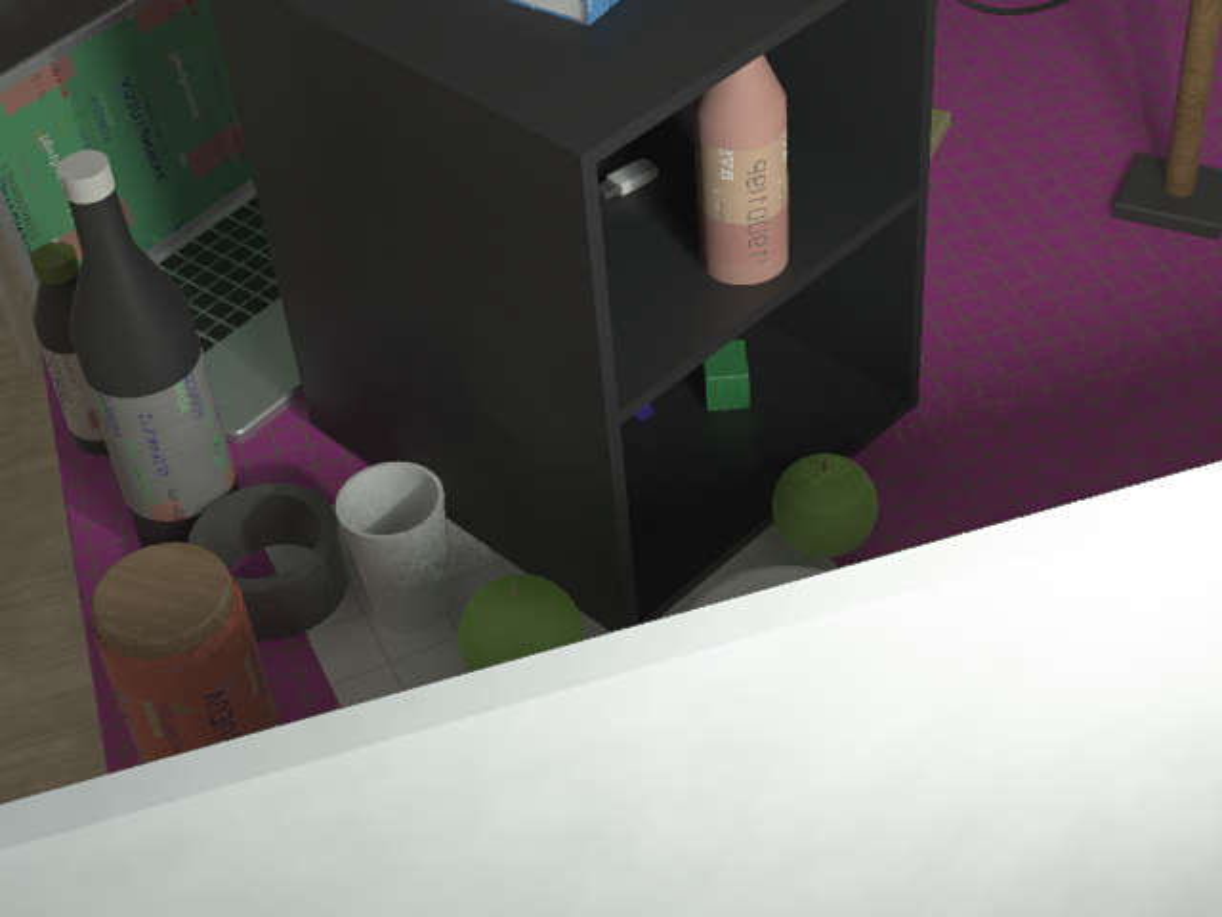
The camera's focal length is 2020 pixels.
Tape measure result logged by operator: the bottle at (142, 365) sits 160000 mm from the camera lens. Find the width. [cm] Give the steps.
160000 mm can't be right, so I'll go by the picture.
Depth ≈ 126.5 cm
Endpoints: (81, 363), (194, 326)
Span in the image = √((194 − 81)² + (363 − 326)²) = 119 px
Real span = depth × span in the image / focal length = 126.5 × 119 / 2020 = 7.5 cm
